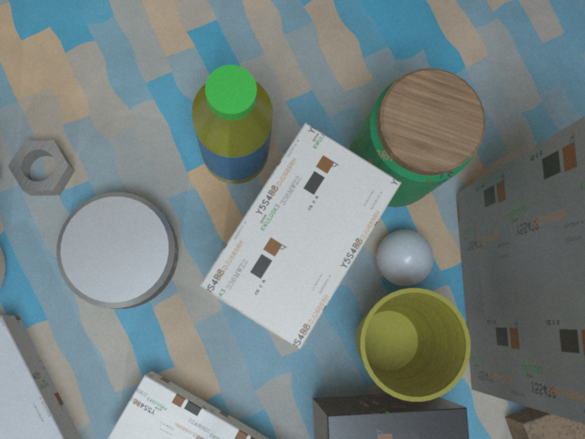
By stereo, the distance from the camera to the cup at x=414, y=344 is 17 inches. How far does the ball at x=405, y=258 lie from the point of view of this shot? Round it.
~16 inches.
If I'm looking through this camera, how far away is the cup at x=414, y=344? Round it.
17 inches.
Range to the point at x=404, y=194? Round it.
~16 inches.
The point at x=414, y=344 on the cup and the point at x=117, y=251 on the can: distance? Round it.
~8 inches.
